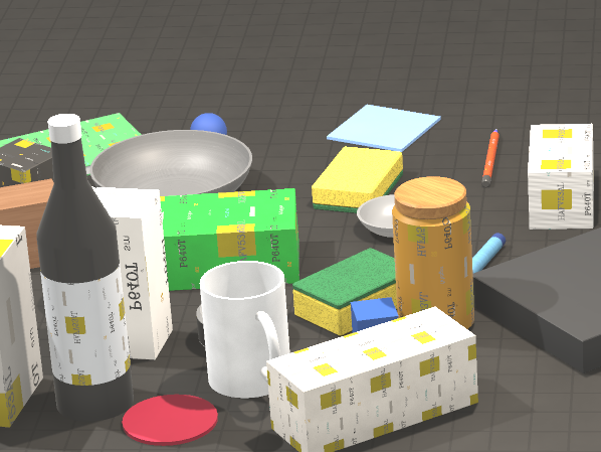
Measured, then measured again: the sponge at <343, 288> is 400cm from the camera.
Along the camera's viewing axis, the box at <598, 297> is 393cm out.
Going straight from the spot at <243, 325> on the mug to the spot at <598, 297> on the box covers 51cm.
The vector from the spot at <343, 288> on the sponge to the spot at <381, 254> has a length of 12cm.
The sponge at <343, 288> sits 400cm from the camera.
